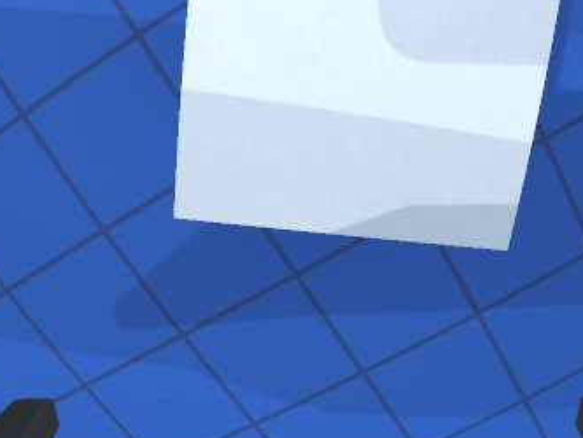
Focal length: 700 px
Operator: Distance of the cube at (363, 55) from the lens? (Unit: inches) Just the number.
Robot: 2.8
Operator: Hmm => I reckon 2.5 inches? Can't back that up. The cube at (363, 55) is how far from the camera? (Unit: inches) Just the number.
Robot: 2.8
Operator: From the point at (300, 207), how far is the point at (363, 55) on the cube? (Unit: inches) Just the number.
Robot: 0.7
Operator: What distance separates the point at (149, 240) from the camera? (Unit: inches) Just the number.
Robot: 4.8
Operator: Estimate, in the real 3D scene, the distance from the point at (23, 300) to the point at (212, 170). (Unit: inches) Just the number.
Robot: 2.7
